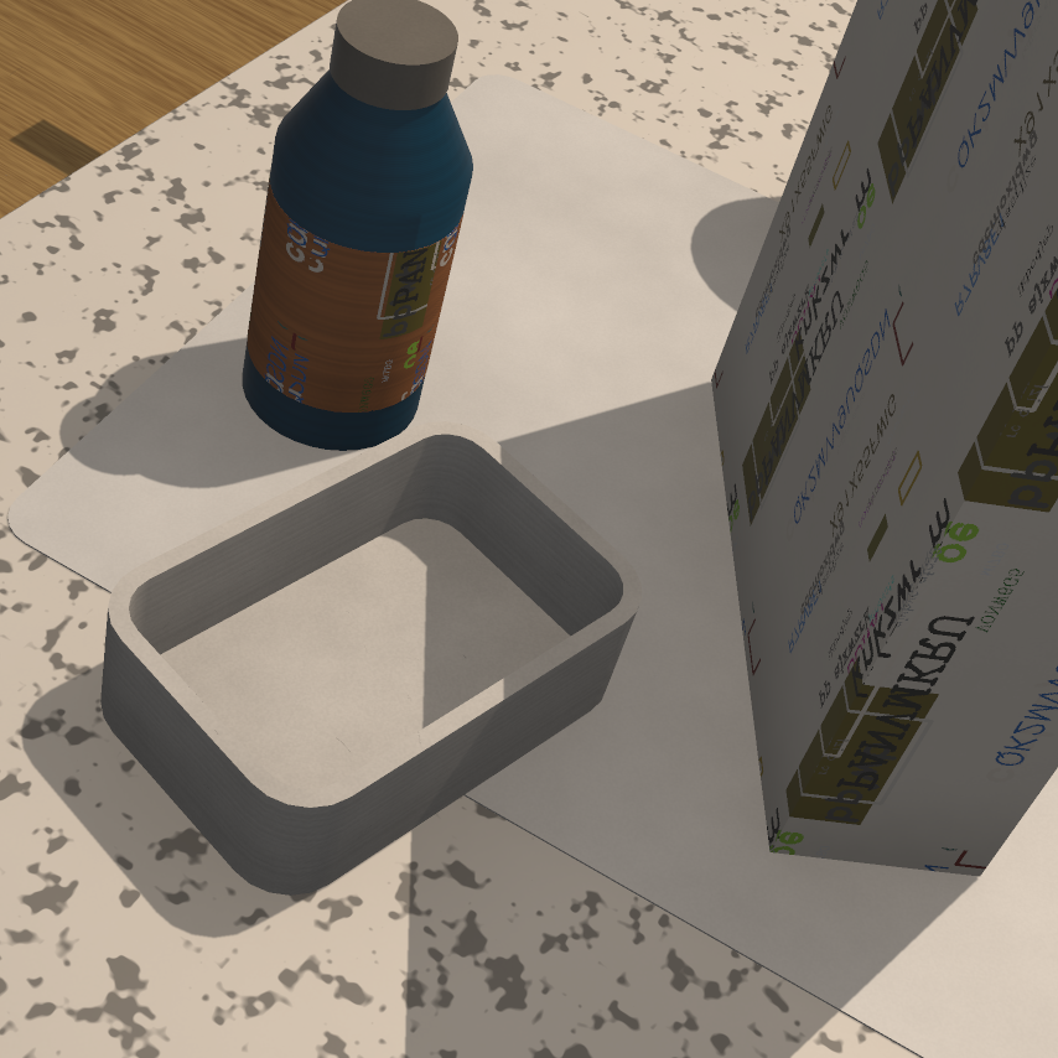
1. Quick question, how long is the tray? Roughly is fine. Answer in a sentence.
The true length of the tray, not its pixel size, is 12 centimeters.
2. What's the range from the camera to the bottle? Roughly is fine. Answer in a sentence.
The camera depth at the bottle is 47 centimeters.
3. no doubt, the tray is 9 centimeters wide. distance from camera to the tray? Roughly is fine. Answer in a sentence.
The z-distance from the camera to the tray is 50 centimeters.
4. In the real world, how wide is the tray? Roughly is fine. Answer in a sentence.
The width across the tray works out to 9 centimeters.
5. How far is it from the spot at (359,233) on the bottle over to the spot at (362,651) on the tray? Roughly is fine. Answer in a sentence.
From the spot at (359,233) on the bottle to the spot at (362,651) on the tray it is 11 centimeters.
